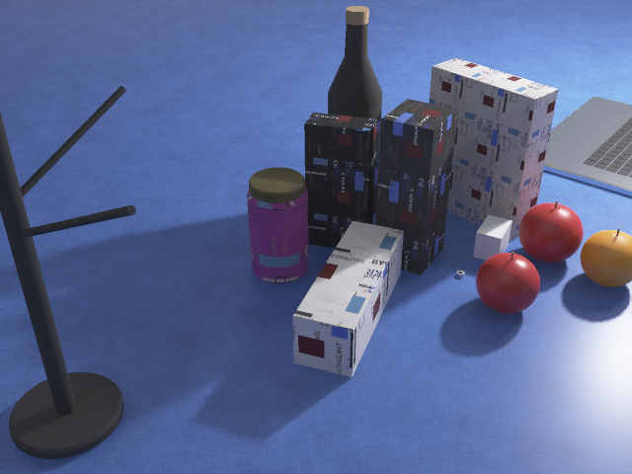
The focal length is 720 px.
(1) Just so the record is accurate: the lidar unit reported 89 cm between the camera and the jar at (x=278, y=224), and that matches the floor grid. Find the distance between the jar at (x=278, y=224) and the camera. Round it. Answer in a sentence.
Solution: Measured from the camera, the jar at (x=278, y=224) is 89 cm away.
